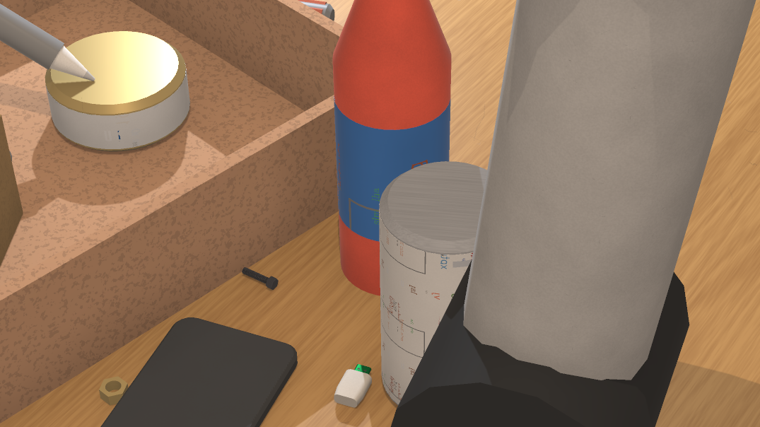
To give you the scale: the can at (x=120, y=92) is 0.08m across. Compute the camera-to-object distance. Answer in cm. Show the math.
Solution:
True size = 8.0 cm (from the question)
Edges: (48, 100), (187, 82)
Size in pixels = √((187 - 48)² + (100 - 82)²) = 140 px
Focal length ≈ 1570 px
Distance from the camera = focal length · true size / size in pixels = 1570 · 8.0 / 140 = 89.7 cm
